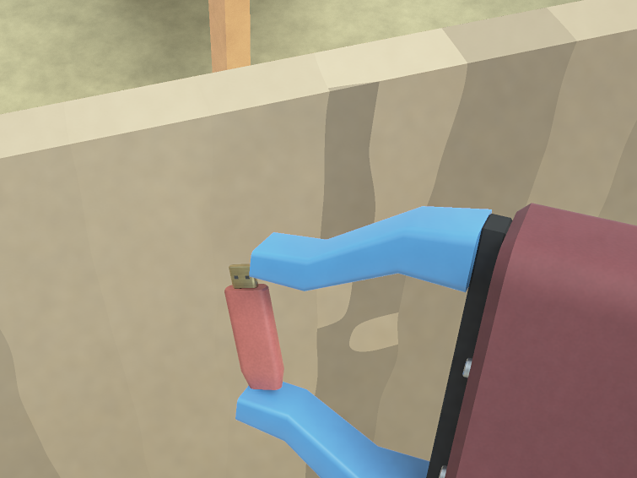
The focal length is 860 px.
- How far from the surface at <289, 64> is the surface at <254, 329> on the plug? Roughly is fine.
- 9 cm
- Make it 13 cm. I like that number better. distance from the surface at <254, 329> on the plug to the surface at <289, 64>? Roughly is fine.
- 9 cm
